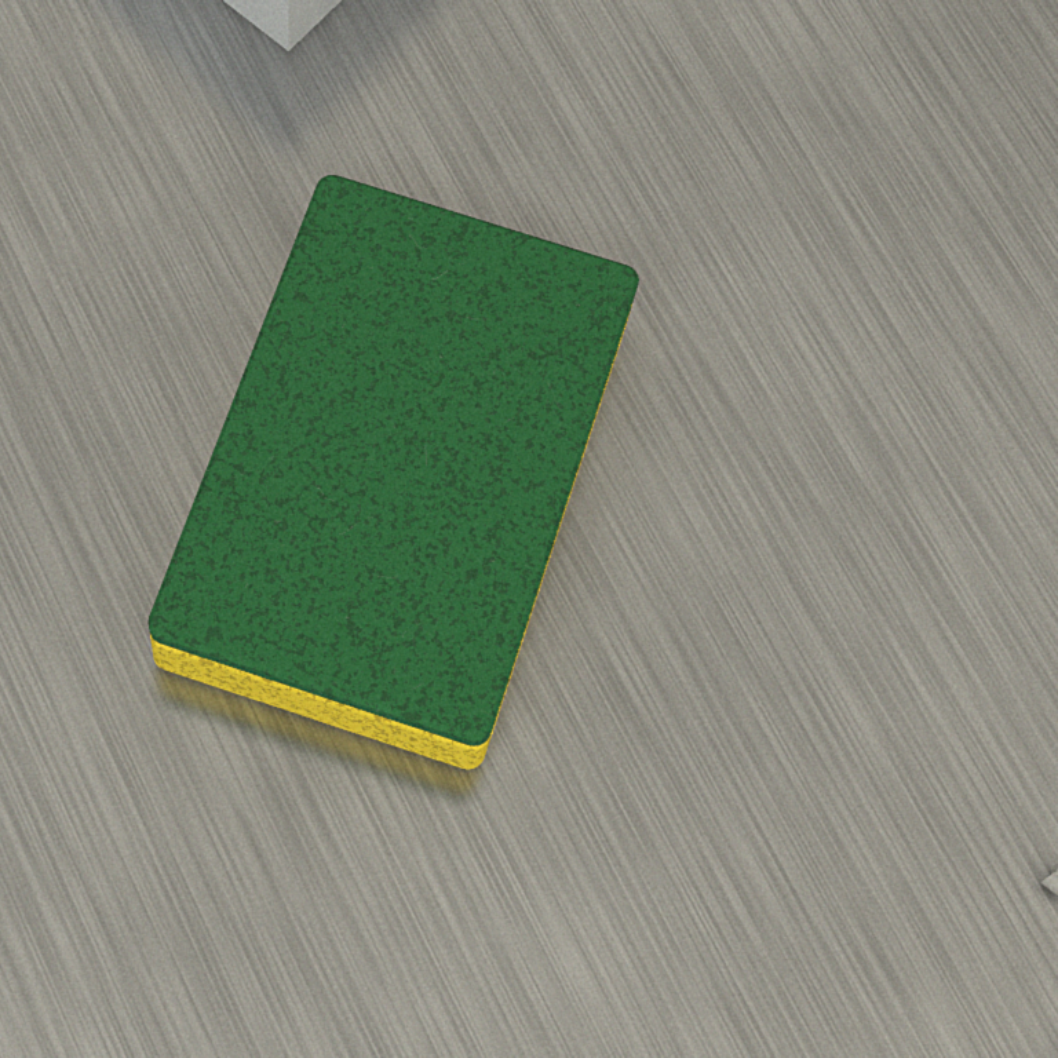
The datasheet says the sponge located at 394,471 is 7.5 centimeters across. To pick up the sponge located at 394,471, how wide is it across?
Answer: 7.5 centimeters
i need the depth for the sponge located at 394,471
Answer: 53.2 centimeters
